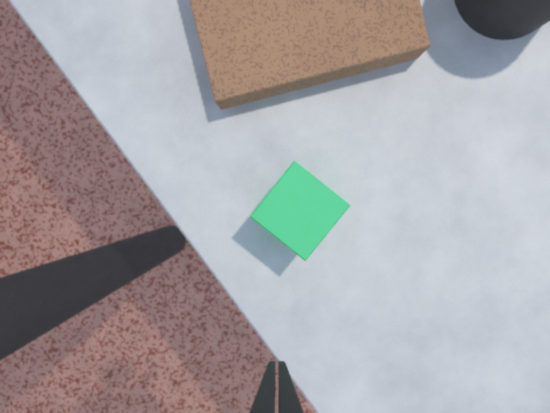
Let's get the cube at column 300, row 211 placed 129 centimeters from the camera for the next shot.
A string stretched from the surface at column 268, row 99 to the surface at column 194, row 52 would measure 7 centimeters.
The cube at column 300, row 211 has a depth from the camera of 23 centimeters.
